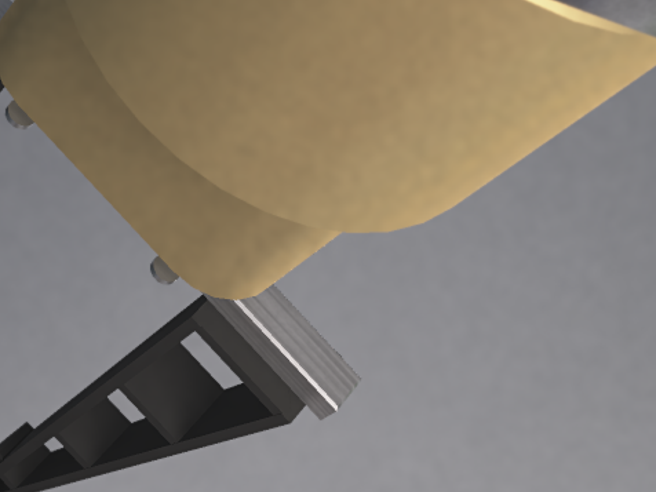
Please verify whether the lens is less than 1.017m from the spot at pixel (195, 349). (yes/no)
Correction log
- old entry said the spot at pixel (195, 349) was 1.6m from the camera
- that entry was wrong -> yes
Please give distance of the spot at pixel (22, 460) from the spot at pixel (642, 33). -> 0.203m
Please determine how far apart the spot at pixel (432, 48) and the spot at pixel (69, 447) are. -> 0.162m
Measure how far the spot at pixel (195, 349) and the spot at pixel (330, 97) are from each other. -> 0.324m
